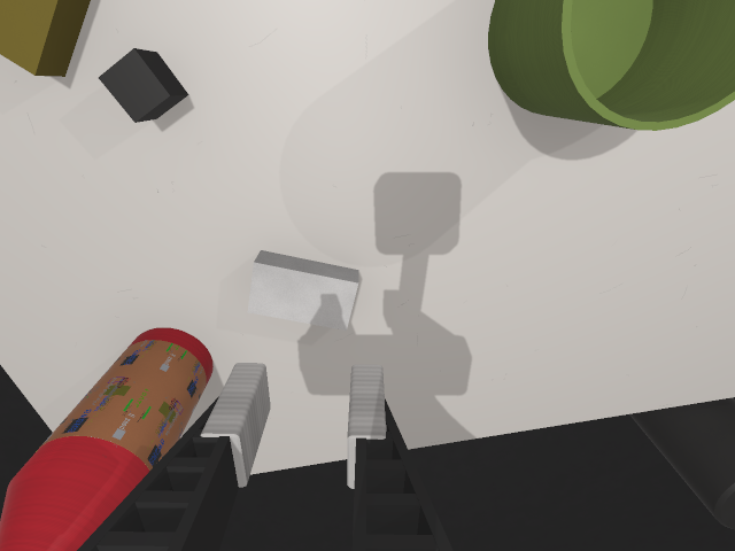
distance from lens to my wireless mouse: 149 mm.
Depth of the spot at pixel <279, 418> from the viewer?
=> 311 mm
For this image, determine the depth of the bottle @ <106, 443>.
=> 188 mm
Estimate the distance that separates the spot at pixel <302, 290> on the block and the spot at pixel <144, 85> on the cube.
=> 131 mm
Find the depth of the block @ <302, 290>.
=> 240 mm
